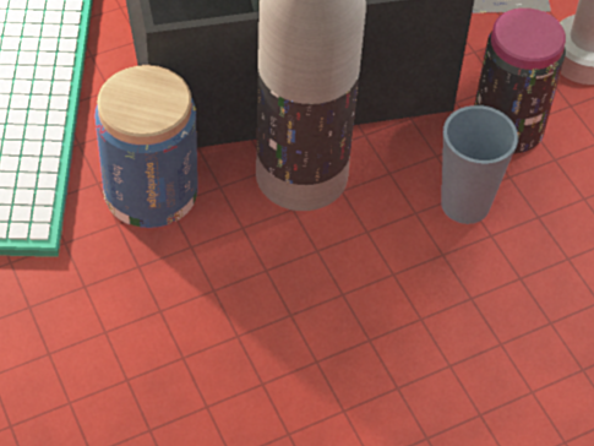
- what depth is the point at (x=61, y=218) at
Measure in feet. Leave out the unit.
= 4.2
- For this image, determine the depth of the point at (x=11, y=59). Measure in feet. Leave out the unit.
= 4.6
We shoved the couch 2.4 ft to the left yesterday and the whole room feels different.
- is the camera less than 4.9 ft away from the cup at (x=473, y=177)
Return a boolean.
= True
